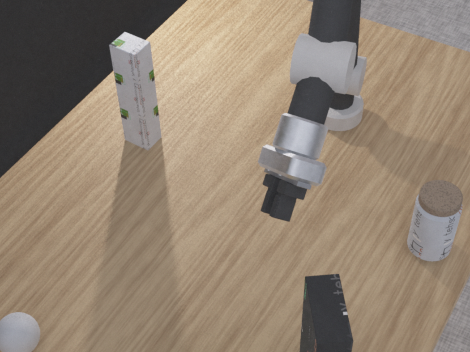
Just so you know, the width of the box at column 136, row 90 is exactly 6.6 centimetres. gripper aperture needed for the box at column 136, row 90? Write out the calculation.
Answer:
Physical size = 6.6 cm (your figure)
No estimate is needed, so the answer is 6.6 cm.
